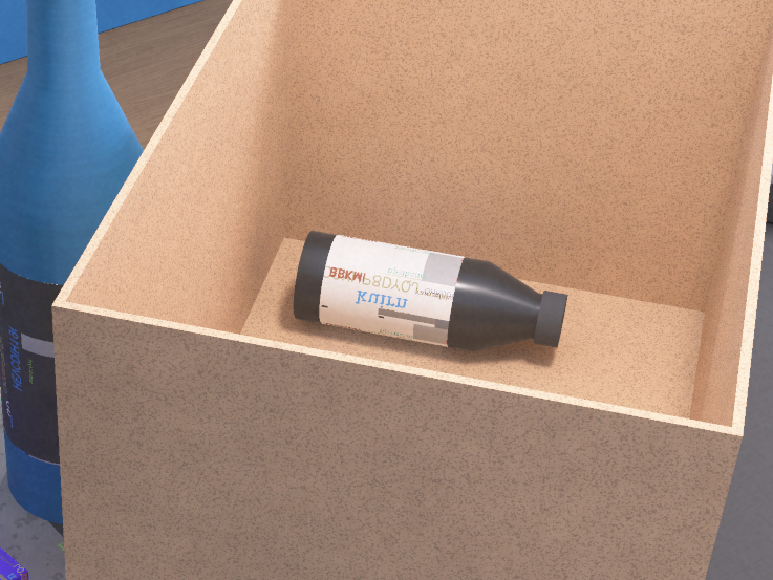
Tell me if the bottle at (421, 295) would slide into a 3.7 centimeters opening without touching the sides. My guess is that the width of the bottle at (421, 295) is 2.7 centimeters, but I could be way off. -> no
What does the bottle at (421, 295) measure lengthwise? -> 14.8 centimeters
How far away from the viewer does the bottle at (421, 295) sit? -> 101.6 centimeters
